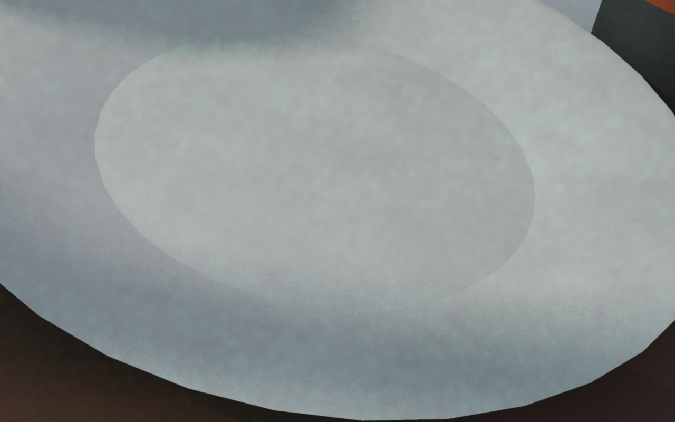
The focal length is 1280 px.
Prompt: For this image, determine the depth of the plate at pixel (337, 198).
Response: Roughly 40.5 centimetres.

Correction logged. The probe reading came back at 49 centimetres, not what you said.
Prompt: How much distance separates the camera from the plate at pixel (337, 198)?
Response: 49 centimetres.

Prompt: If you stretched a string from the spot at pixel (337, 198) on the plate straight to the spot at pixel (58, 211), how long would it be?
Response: Roughly 10.6 centimetres.

